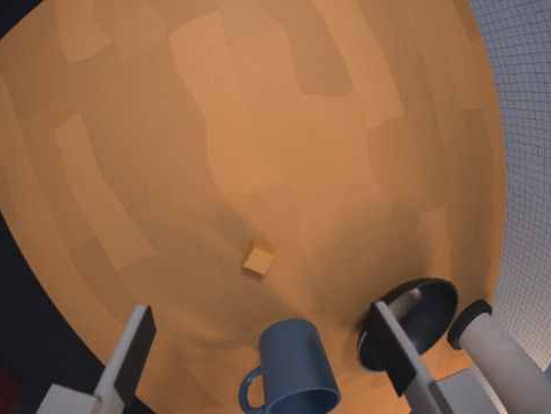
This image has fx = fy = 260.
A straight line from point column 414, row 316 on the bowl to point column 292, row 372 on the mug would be 18.5 cm long.
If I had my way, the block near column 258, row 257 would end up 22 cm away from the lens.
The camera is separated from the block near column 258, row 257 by 20.6 cm.
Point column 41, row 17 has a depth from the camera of 12.7 cm.
